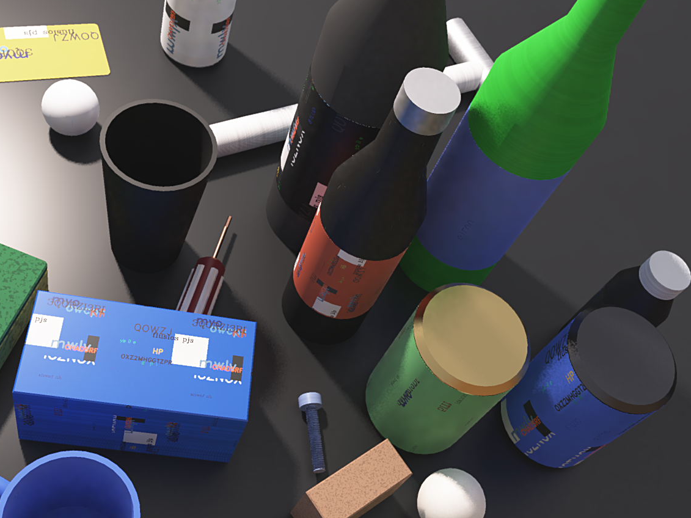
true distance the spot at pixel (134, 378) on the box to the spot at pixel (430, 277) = 244mm
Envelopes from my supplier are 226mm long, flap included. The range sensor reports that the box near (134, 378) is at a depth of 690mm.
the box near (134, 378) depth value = 690mm
